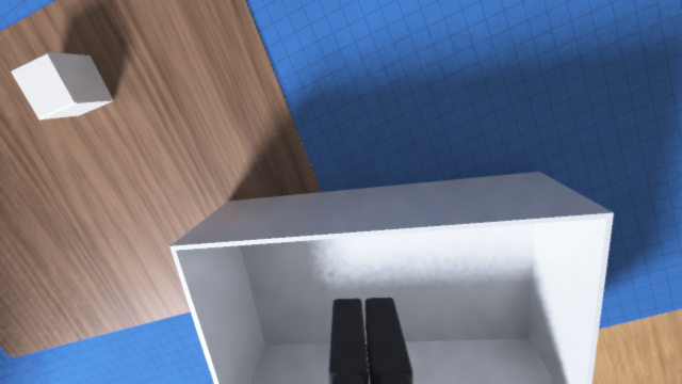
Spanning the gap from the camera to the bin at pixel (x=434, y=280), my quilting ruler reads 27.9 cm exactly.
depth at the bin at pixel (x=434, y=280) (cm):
27.9
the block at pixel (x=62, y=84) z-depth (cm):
22.6
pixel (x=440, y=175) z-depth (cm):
25.4
